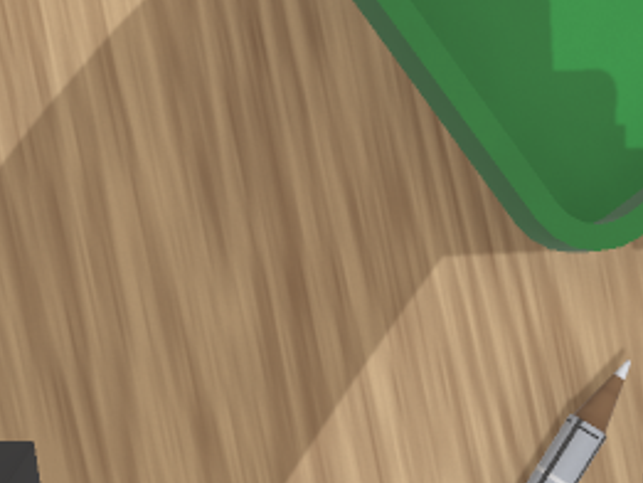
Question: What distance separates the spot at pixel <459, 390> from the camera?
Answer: about 19.3 cm

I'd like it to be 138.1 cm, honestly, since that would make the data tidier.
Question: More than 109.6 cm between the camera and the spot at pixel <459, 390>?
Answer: no

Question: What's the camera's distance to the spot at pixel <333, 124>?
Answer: about 19.4 cm

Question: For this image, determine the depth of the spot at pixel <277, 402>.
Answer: about 19.1 cm

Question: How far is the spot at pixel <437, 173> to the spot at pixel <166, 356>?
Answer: about 7.7 cm

